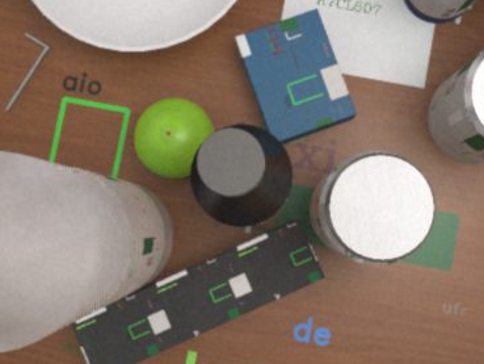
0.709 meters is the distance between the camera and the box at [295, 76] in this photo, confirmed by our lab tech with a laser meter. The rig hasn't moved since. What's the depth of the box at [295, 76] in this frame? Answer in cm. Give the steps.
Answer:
Depth ≈ 70.9 cm, as given
So the depth is 70.9 cm.
